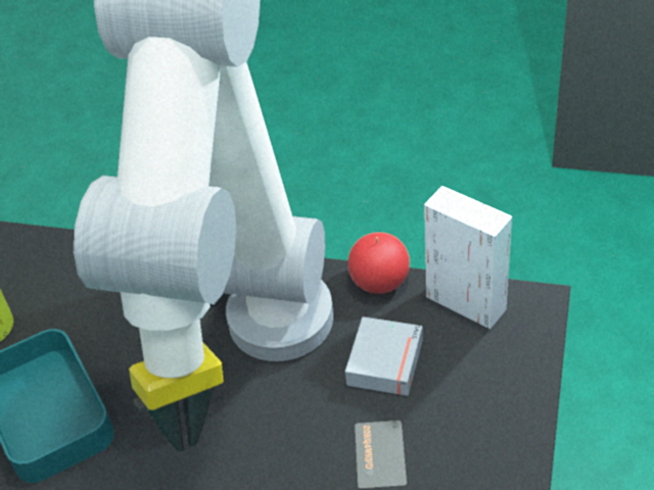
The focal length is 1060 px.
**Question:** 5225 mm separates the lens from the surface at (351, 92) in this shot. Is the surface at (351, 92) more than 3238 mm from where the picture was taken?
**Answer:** yes

